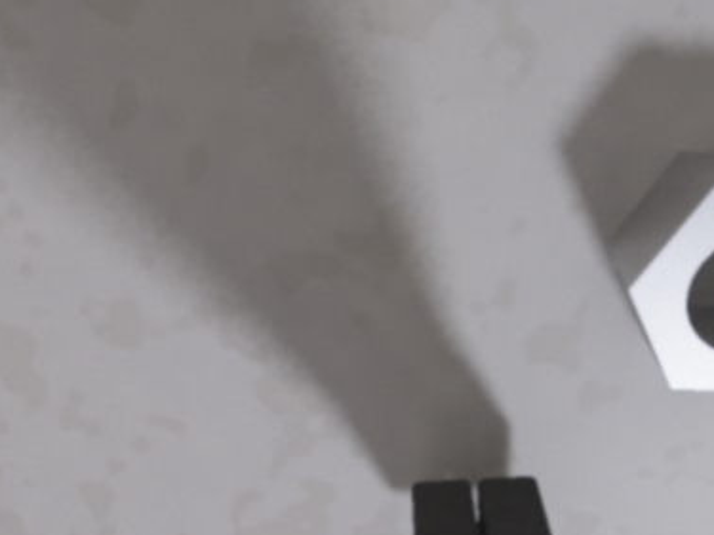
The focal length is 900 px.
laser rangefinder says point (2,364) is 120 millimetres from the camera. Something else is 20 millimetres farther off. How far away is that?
140 millimetres
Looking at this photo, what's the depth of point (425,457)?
125 millimetres
